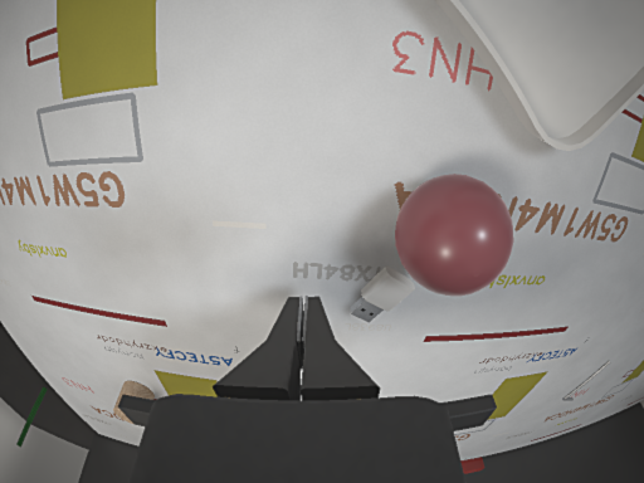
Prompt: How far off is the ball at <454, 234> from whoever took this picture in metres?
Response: 0.087 m

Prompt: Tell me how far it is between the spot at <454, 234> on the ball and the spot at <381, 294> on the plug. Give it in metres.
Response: 0.062 m

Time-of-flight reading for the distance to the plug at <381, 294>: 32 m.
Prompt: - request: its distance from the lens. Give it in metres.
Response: About 0.141 m, going by the photo. Is 32 m a typo?

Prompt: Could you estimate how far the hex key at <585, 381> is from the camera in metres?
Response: 0.233 m

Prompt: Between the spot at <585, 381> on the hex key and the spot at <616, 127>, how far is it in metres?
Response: 0.279 m

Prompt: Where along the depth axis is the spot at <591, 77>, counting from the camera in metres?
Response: 0.085 m

